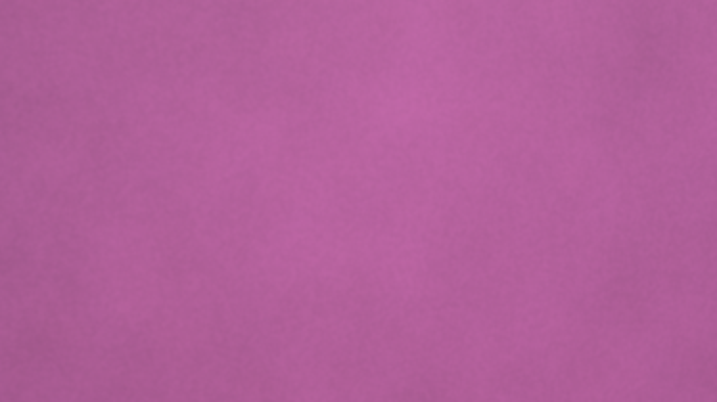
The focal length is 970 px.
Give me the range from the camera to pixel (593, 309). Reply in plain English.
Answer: Roughly 139 mm.
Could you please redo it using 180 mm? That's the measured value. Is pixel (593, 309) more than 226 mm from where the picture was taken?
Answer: no
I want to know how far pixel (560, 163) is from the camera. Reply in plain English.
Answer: The camera is 176 mm from pixel (560, 163).
